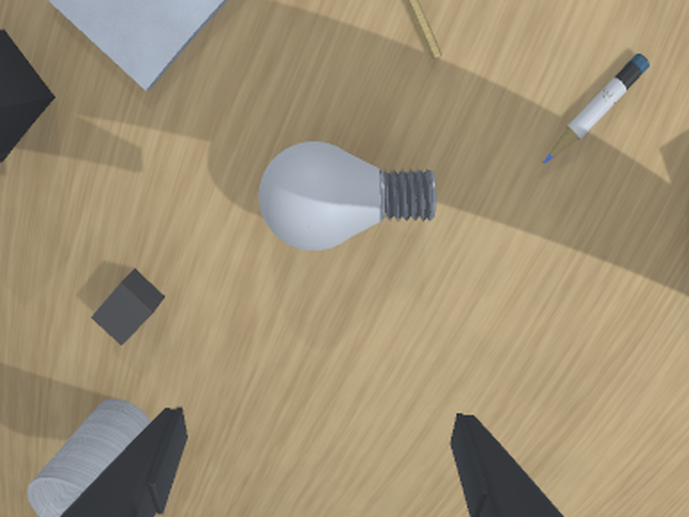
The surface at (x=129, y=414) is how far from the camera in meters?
about 0.312 m
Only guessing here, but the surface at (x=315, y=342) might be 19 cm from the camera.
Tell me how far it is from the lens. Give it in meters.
about 0.3 m
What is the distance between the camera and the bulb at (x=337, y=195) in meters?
about 0.216 m
